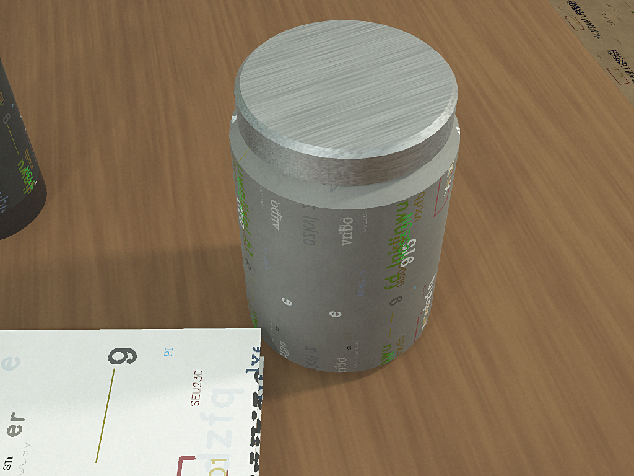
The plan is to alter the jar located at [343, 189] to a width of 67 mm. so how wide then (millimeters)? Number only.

73

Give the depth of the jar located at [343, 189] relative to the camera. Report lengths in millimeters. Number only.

240

